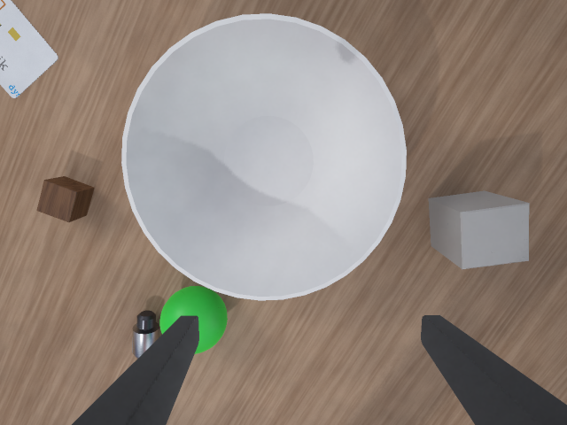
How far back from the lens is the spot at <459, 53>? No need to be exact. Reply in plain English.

The spot at <459, 53> has a depth from the camera of 28 cm.

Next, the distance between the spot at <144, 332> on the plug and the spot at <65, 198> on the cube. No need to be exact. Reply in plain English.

Straight-line distance, the spot at <144, 332> on the plug to the spot at <65, 198> on the cube: 13 cm.

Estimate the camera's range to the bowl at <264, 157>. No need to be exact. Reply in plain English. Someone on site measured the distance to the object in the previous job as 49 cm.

Along the camera's viewing axis, the bowl at <264, 157> is 30 cm out.

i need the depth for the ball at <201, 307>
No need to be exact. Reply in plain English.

The camera sees the ball at <201, 307> at a depth of 28 cm.

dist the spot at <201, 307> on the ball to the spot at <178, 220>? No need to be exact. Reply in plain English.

Measured in 3D, the distance from the spot at <201, 307> on the ball to the spot at <178, 220> is 7 cm.

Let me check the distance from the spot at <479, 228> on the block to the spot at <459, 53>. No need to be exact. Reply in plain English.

A straight line from the spot at <479, 228> on the block to the spot at <459, 53> would be 14 cm long.

